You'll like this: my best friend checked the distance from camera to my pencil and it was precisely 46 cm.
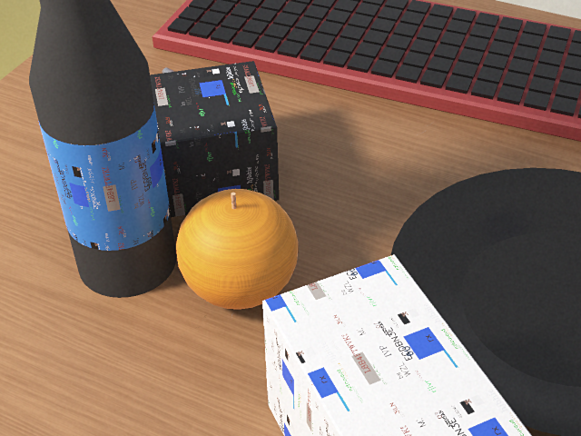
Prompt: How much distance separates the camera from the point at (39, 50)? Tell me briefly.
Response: It's roughly 42 cm from the lens.

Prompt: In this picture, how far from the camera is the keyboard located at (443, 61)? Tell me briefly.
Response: I'd say 66.2 cm.

